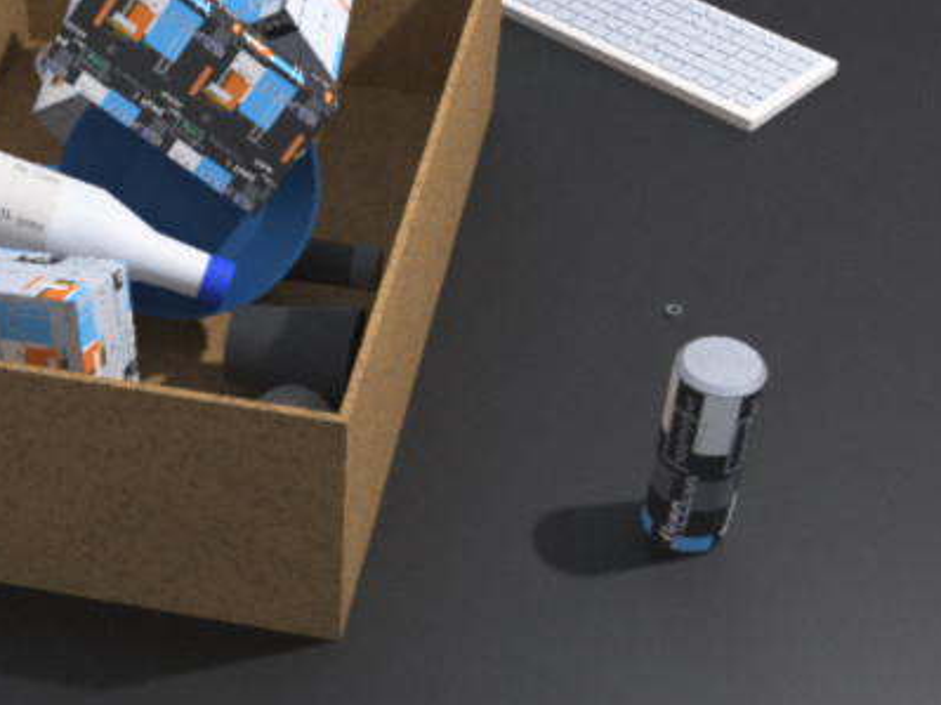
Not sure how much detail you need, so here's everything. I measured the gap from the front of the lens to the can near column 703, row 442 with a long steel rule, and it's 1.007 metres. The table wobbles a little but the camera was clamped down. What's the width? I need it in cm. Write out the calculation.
Distance = 100.7 cm (from the question)
Edge pixels: (658, 434), (745, 454)
Apparent size = sqrt((745 - 658)^2 + (454 - 434)^2) = 89 px
Focal length: about 1720 px
True size = distance * apparent size / focal length = 100.7 * 89 / 1720 = 5.2 cm
